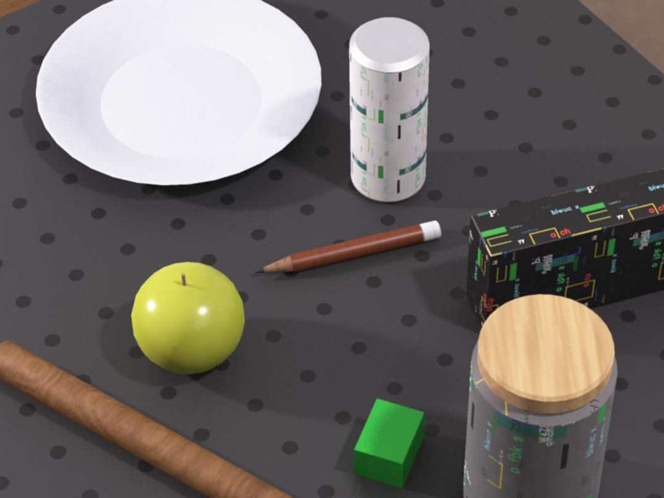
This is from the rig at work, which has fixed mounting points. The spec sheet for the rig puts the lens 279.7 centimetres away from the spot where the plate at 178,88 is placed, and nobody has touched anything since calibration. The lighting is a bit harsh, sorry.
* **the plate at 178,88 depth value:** 279.7 centimetres.
